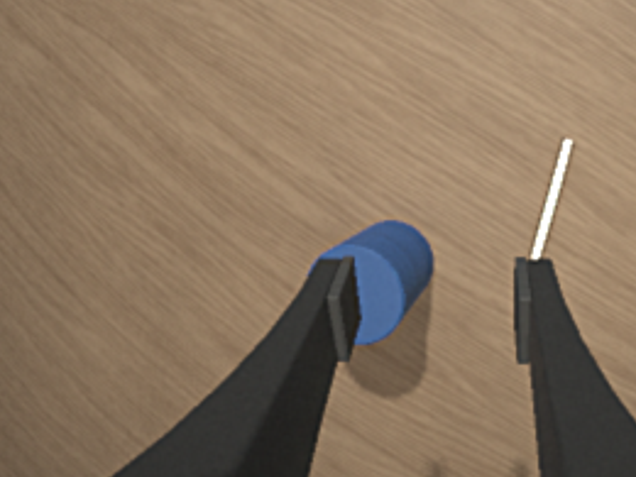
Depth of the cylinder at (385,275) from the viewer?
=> 23.6 cm
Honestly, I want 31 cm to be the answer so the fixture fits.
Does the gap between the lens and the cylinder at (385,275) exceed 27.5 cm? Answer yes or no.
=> no
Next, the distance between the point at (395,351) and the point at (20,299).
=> 29.5 cm
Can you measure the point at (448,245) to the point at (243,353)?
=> 14.2 cm
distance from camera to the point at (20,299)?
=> 42.4 cm
